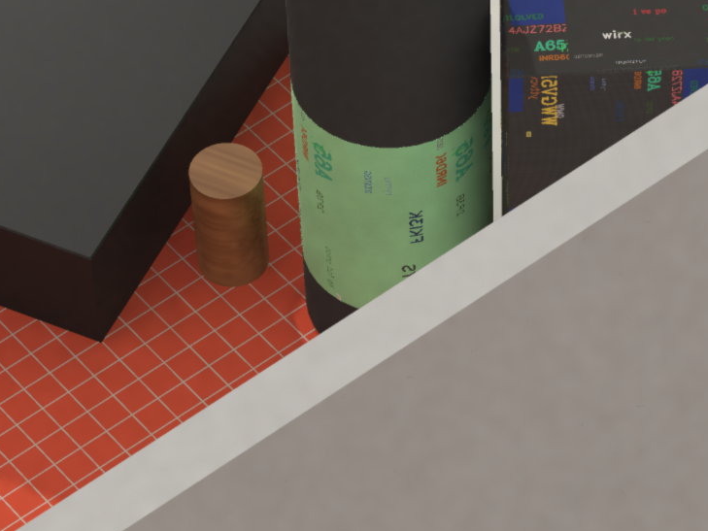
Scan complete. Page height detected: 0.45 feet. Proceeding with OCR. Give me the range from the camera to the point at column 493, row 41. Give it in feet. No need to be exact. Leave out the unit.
7

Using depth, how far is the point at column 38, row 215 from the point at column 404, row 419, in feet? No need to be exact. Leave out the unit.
2

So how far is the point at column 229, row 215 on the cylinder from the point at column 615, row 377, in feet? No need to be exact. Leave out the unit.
2

